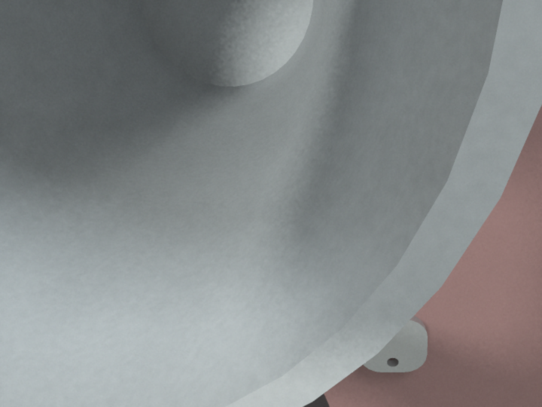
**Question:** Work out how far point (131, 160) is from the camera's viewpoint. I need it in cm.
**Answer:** 8.1 centimeters

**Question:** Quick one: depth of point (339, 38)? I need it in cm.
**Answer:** 6.6 centimeters

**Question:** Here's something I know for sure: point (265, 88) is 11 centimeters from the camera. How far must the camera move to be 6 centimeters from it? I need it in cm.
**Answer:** 5 centimeters

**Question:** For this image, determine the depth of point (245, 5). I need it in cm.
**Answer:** 11.4 centimeters

